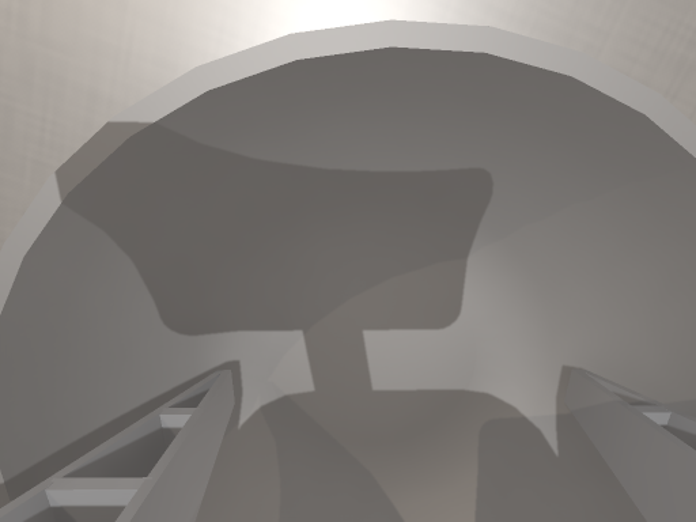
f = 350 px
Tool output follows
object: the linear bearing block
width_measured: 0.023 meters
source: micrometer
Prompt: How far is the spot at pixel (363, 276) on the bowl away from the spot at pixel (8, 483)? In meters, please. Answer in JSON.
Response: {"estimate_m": 0.08}

